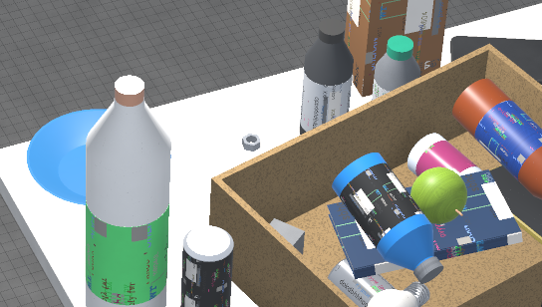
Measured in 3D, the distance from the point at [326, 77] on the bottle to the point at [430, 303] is 1 ft.
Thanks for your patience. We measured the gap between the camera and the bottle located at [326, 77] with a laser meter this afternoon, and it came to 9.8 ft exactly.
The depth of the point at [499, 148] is 9.6 ft.
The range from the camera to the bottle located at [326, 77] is 9.8 ft.
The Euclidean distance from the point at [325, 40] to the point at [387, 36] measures 0.4 ft.
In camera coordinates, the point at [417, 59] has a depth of 10.2 ft.
